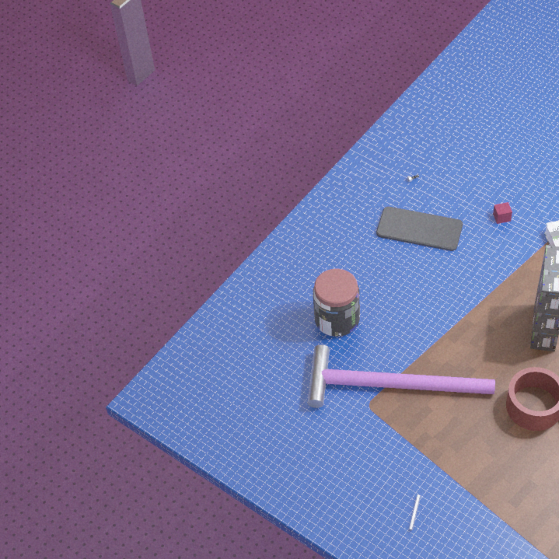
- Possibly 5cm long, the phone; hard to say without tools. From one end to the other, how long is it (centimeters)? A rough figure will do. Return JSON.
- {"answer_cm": 15}
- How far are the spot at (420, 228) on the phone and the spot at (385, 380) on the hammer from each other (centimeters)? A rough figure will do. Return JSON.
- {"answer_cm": 35}
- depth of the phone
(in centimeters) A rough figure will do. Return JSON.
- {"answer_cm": 216}
